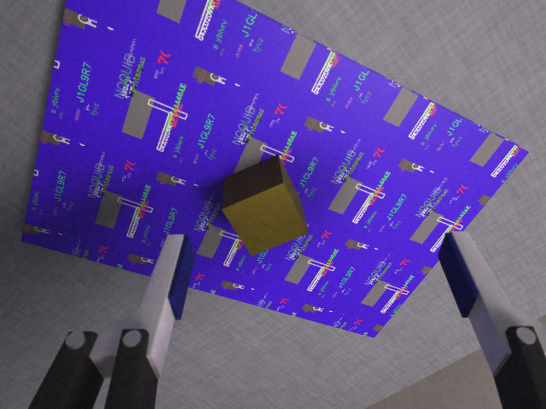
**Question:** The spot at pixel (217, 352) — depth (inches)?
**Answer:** 11.4

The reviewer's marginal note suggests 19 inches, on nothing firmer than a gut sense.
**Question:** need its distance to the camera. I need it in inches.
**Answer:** 11.4

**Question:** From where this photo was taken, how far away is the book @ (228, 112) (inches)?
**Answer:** 7.3

